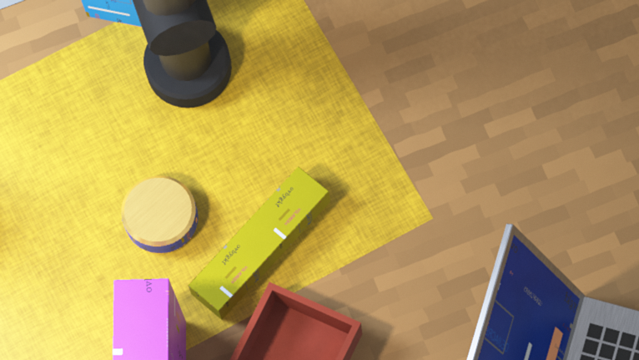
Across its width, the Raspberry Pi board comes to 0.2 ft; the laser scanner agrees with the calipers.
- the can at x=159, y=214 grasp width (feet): 0.3
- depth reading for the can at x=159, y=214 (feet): 7.9
